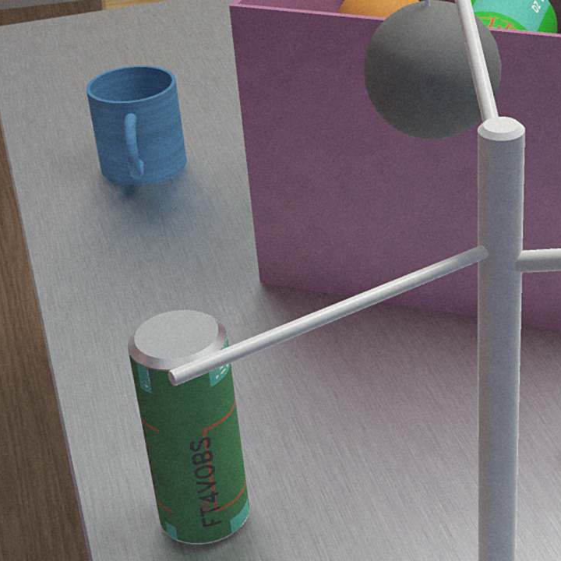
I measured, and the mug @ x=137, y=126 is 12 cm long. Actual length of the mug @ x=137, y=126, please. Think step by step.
True size = 12.0 cm (given)
Answer: 12.0 cm
